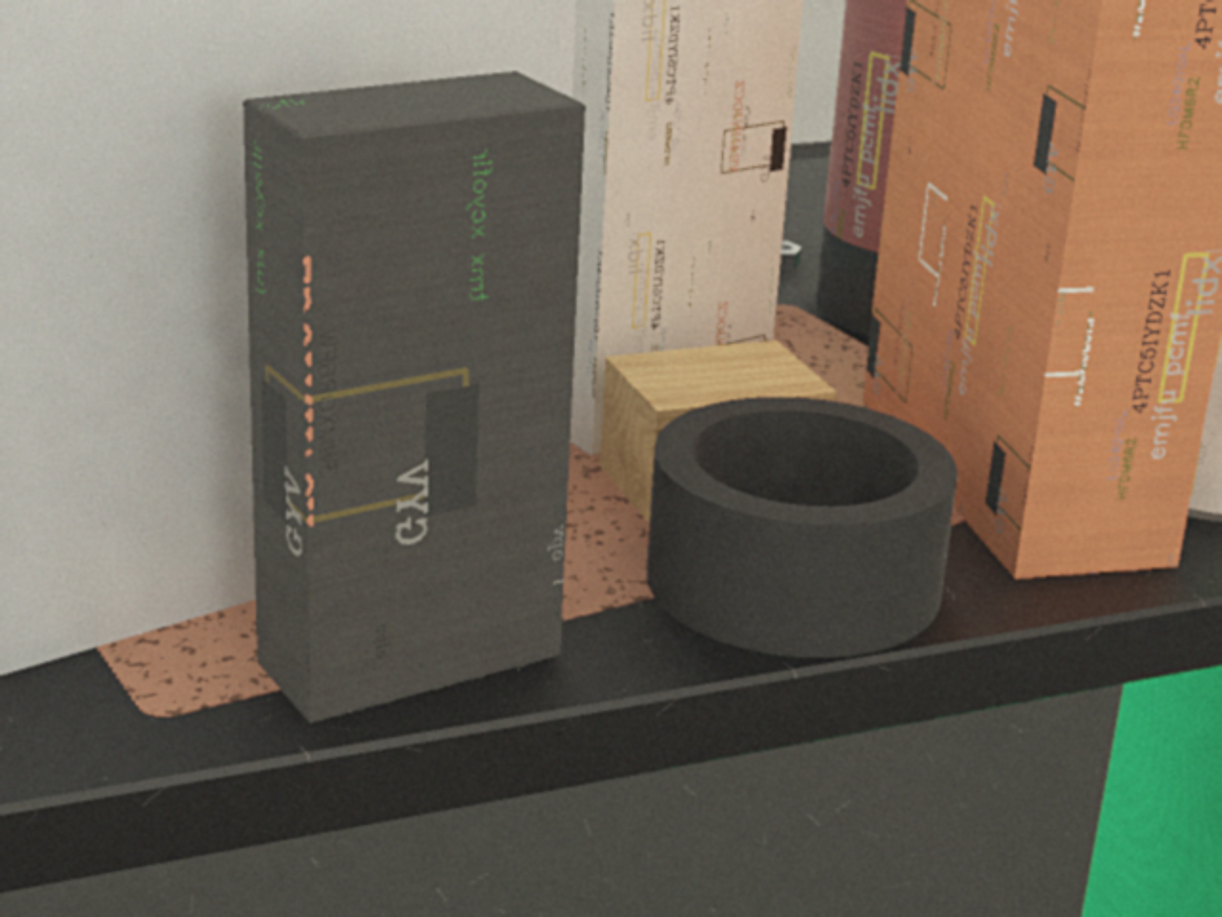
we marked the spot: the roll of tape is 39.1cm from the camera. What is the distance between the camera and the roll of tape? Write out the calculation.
Depth = 39.1 cm (your figure)
No estimate is needed, so the answer is 39.1 cm.
